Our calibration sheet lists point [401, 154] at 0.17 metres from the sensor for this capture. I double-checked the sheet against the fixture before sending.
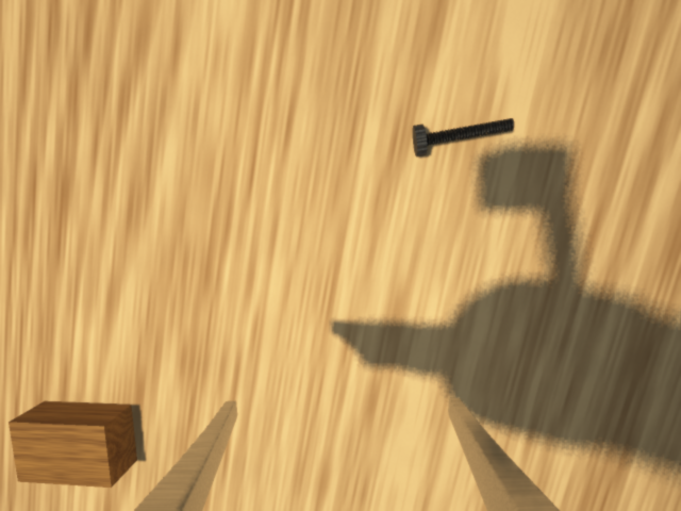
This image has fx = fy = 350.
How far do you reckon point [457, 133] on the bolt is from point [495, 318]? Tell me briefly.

Straight line: 0.093 metres.

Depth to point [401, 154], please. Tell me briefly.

Using the given value, 0.17 metres.

